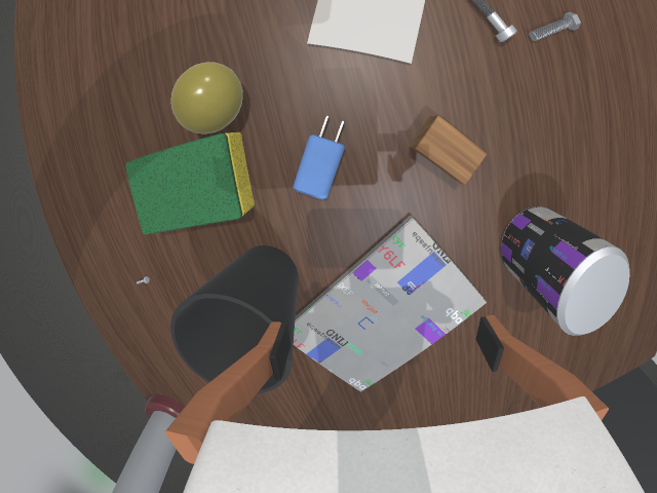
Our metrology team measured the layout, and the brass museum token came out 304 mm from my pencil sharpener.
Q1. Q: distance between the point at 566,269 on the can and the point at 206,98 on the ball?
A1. 269 mm

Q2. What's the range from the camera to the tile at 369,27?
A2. 197 mm

